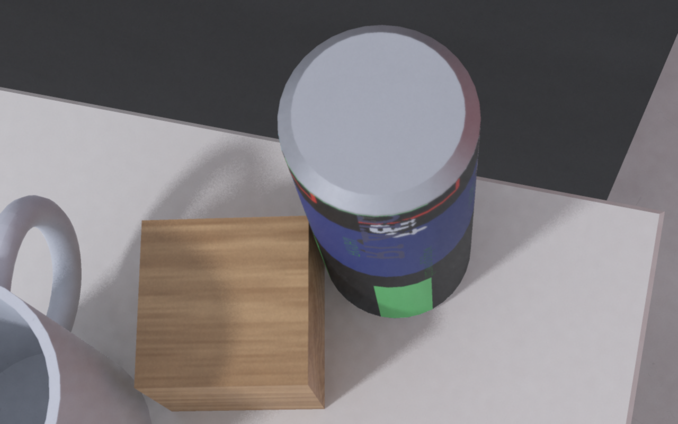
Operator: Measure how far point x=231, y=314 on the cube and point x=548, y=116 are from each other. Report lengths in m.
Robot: Around 0.415 metres, point to point.
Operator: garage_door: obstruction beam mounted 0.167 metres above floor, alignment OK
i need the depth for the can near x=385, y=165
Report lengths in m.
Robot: Roughly 0.305 metres.
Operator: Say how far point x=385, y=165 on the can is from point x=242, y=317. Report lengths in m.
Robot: Estimated: 0.096 metres.
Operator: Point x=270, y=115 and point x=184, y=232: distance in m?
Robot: It comes to 0.48 metres.
